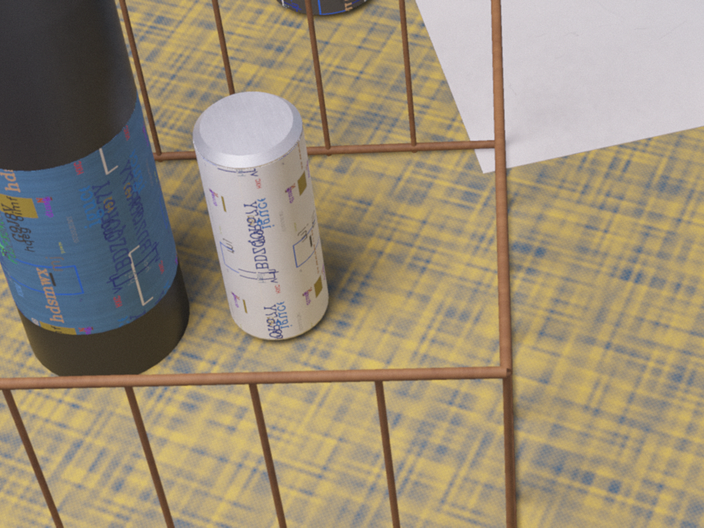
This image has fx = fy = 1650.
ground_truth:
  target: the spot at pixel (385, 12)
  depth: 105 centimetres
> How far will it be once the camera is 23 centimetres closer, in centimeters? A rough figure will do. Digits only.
82
